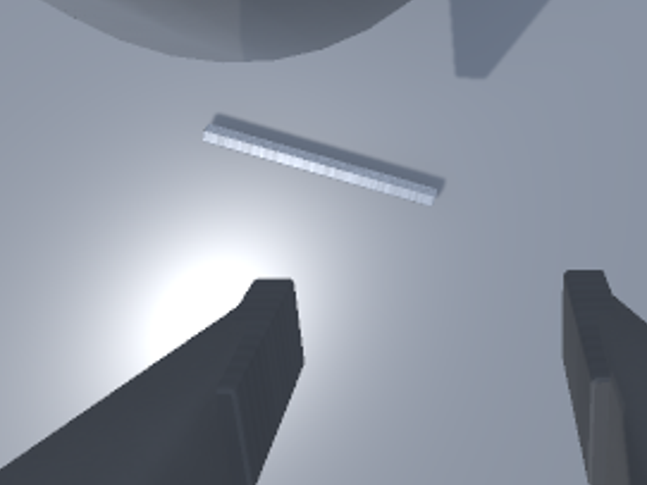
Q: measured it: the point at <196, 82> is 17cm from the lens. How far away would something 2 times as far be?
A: That would be 34cm.
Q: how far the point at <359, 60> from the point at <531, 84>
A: Straight line: 3.8cm.
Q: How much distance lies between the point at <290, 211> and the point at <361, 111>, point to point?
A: I get 3.1cm.
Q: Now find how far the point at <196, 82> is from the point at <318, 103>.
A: I get 2.7cm.
